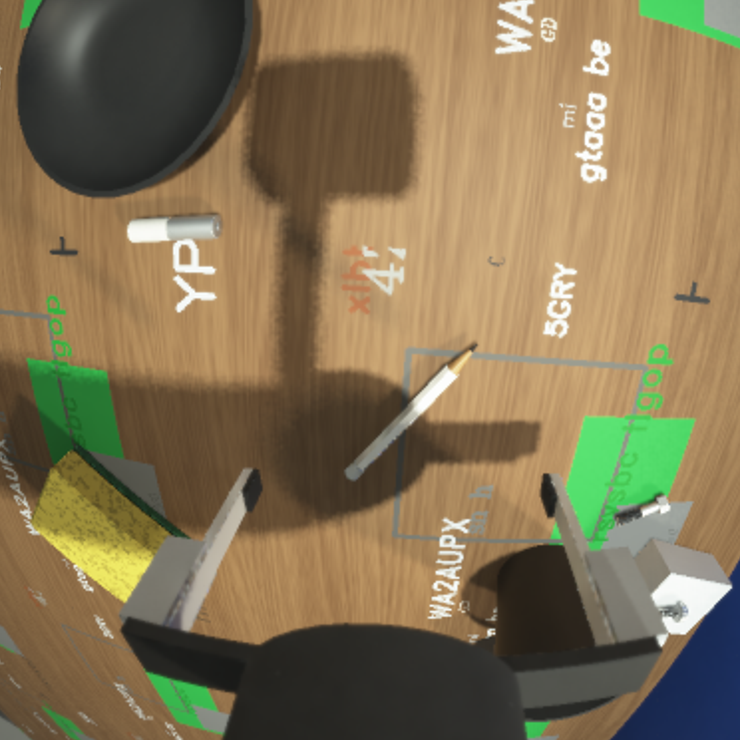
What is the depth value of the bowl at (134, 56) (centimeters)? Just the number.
16.3

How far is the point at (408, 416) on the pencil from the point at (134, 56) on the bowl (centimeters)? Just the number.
20.7

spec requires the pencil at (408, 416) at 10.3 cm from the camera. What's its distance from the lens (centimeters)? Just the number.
21.1

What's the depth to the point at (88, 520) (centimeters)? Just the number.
23.5

